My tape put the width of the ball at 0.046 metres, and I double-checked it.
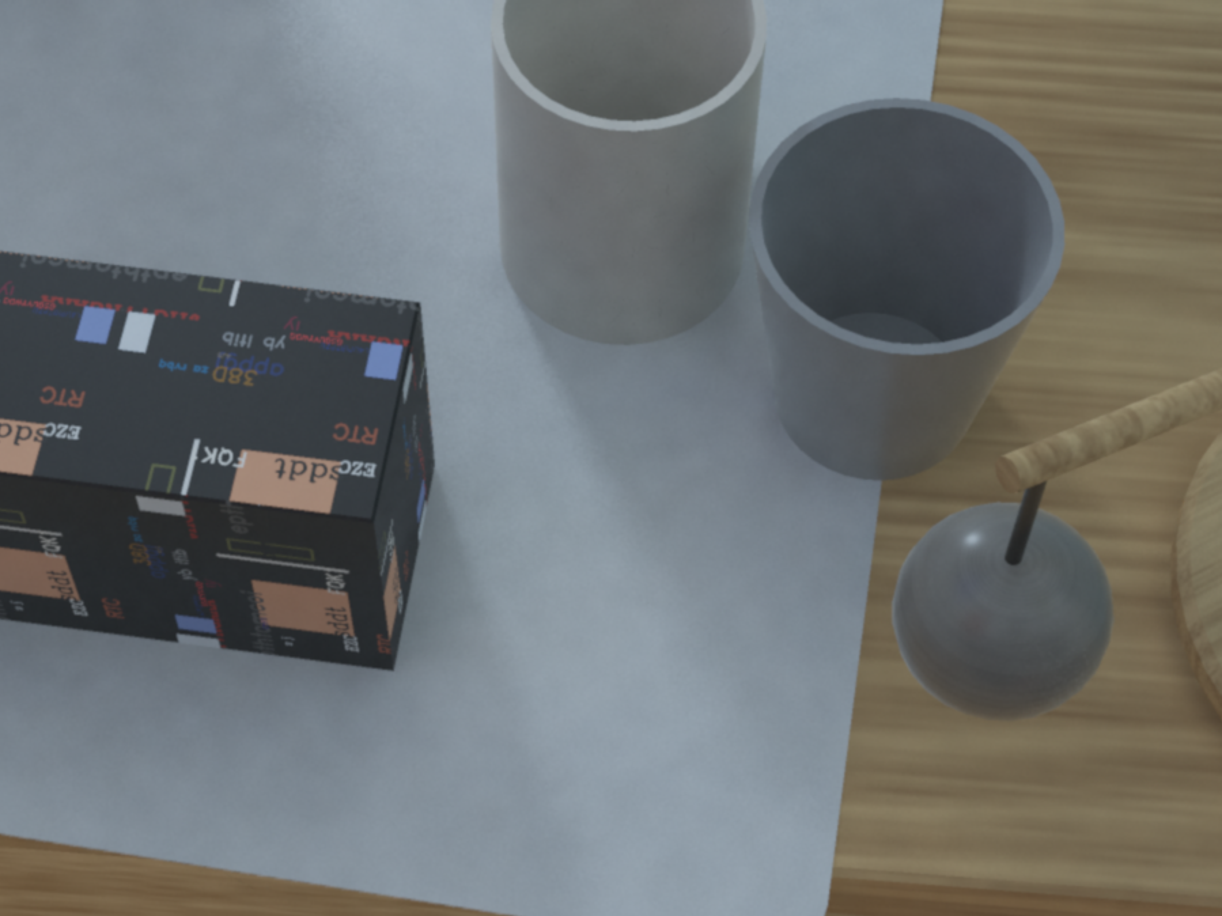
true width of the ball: 0.046 metres
